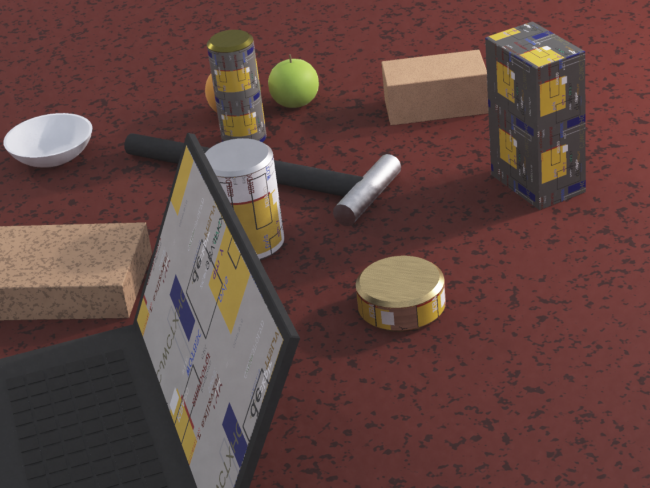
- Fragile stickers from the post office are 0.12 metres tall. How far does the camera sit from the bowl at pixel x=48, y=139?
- The z-distance from the camera to the bowl at pixel x=48, y=139 is 1.8 metres.
